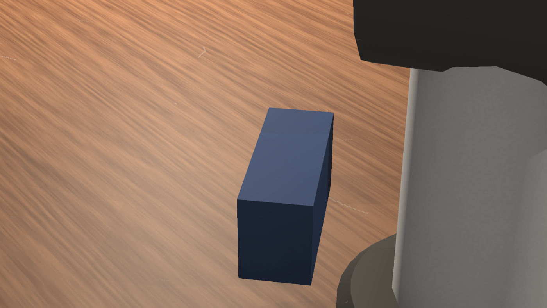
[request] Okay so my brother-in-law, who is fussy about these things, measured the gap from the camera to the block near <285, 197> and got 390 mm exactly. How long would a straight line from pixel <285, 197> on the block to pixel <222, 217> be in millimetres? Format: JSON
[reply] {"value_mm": 68}
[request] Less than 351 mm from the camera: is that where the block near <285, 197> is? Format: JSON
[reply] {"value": false}
